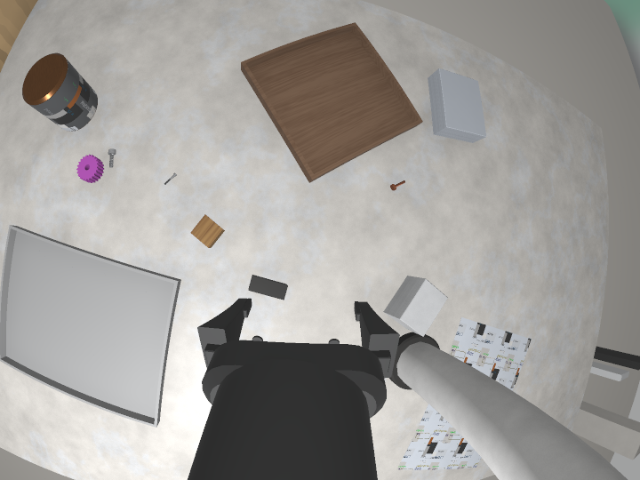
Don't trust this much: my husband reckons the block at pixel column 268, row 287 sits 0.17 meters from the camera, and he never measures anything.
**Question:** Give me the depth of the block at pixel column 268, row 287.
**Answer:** about 0.388 meters

